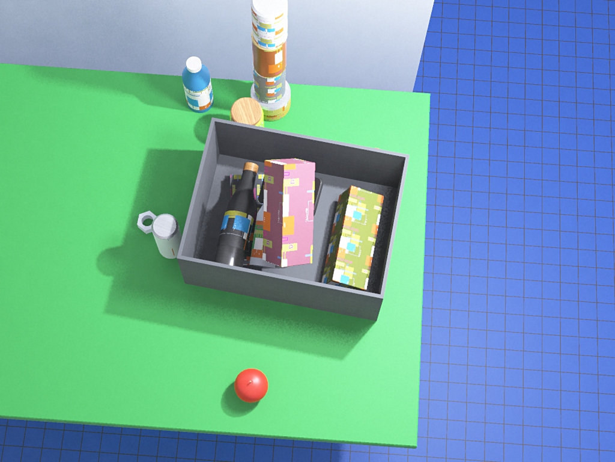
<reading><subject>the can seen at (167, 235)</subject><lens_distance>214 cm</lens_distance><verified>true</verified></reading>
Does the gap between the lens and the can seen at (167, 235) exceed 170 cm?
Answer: yes
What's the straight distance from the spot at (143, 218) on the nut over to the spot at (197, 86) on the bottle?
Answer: It comes to 30 cm.
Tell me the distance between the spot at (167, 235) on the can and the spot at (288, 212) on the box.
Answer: It comes to 26 cm.
